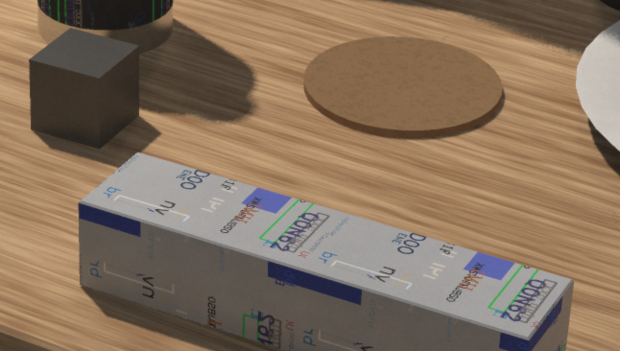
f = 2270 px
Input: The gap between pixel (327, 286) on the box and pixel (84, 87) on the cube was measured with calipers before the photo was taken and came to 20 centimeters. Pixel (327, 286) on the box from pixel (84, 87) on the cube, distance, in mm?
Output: 200 millimeters
